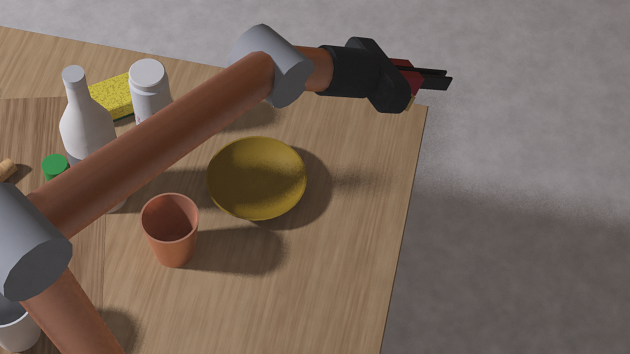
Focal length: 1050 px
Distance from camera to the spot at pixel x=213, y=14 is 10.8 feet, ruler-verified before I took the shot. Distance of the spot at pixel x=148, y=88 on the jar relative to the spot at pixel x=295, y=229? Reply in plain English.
It comes to 1.1 feet.
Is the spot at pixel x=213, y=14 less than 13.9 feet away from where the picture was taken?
yes
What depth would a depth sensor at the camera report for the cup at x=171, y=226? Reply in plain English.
The depth is 5.7 feet.
